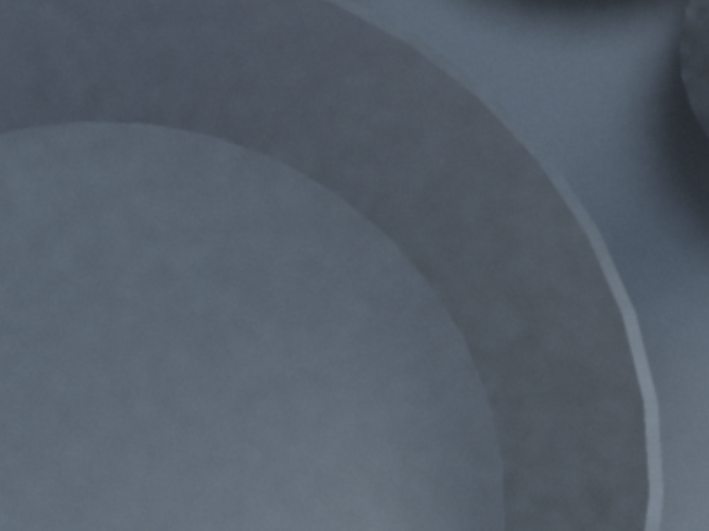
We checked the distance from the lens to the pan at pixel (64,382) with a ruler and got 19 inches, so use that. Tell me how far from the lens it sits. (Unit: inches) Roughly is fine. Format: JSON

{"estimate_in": 19}

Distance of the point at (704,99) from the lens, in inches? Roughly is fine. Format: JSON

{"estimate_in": 20}

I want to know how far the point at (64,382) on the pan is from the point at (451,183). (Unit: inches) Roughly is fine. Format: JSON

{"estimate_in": 3}

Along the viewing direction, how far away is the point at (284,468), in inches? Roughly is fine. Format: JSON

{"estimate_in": 19}

